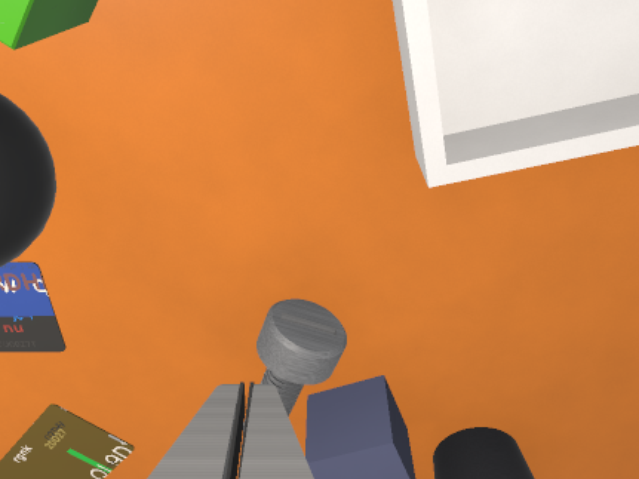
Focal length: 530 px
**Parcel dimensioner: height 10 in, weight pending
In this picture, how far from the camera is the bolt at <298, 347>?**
about 8.8 in

